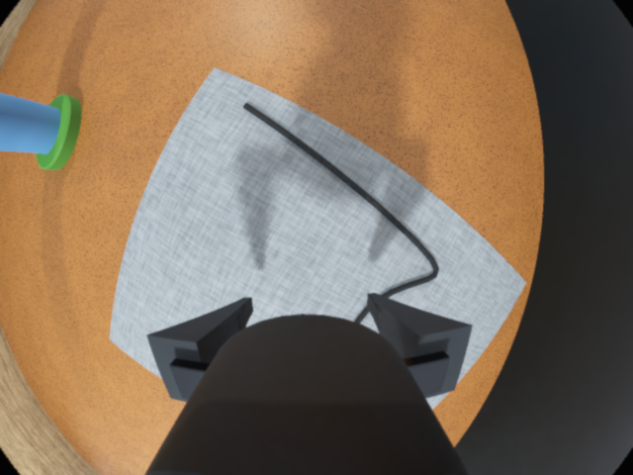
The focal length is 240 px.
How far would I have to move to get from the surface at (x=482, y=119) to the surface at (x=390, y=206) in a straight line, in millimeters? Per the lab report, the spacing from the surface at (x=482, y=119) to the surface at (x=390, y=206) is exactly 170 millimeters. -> 170
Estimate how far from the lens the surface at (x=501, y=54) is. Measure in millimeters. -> 193
